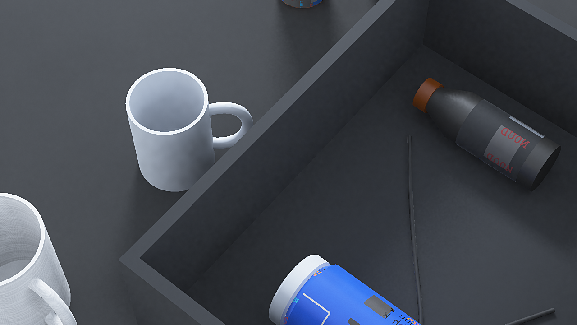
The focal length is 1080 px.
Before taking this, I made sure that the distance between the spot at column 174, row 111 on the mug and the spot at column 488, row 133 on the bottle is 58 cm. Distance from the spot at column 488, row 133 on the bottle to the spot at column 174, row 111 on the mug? 58 cm
